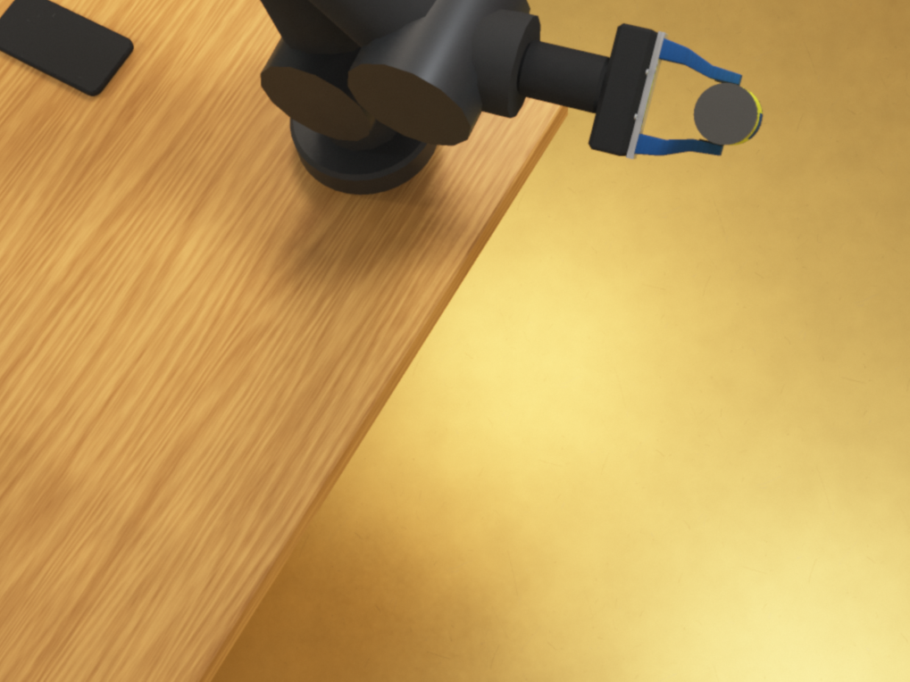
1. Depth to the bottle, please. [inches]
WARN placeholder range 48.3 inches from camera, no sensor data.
43.6 inches
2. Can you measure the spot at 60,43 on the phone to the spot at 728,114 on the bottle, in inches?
28.9 inches
